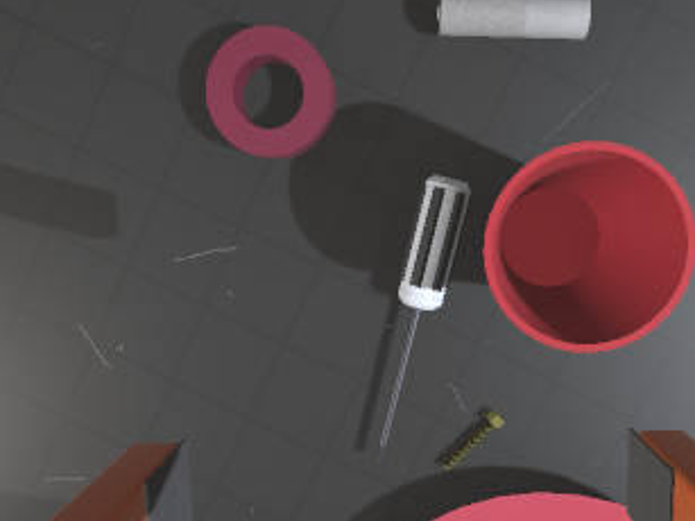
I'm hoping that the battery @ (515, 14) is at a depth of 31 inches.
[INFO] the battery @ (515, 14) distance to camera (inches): 13
